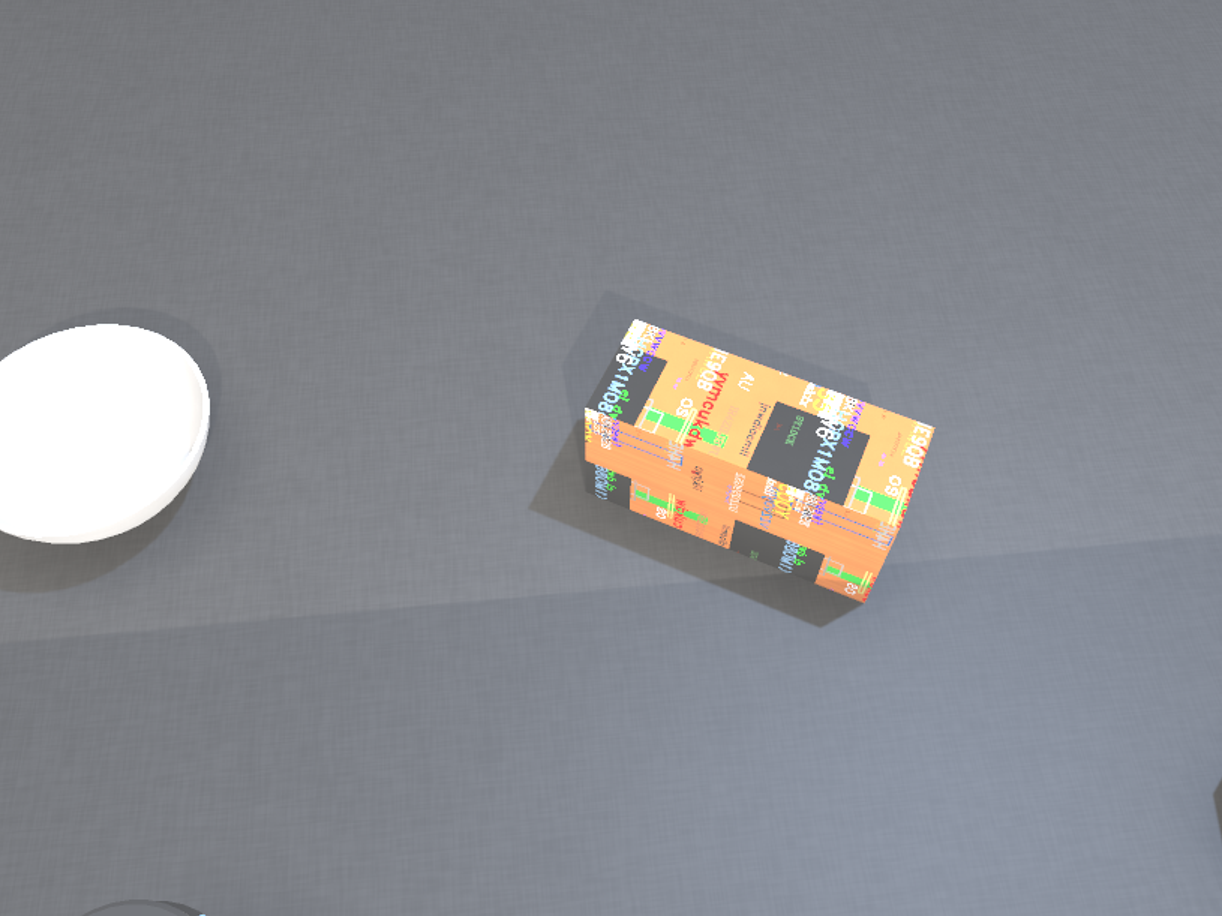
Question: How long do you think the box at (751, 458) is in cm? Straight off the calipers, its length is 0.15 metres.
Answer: The span of the box at (751, 458) along its longest direction is 15 cm.

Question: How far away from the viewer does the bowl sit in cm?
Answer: The depth at the bowl is 60.7 cm.

